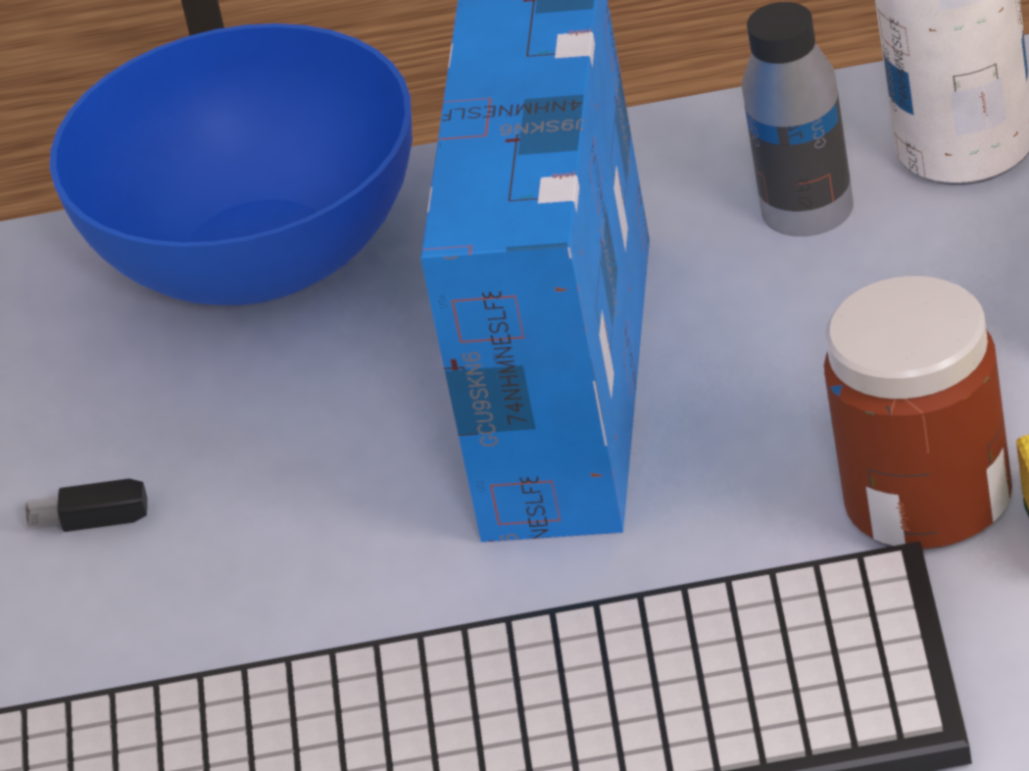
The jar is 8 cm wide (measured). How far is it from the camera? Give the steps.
Real span ≈ 8.0 cm (as stated)
Opposite edges: (832, 423), (1001, 402)
Apparent span = √((1001 - 832)² + (423 - 402)²) = 170 px
Focal length ≈ 5170 px
Distance = focal length × real span / apparent span = 5170 × 8.0 / 170 = 243.3 cm
